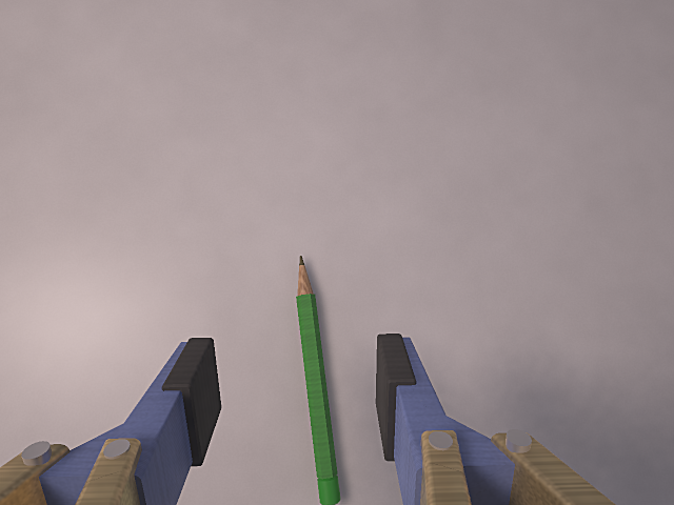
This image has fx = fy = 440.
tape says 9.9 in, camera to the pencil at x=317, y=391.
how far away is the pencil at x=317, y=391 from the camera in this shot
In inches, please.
9.9 in.
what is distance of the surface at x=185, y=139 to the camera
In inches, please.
Depth: 11.5 in.
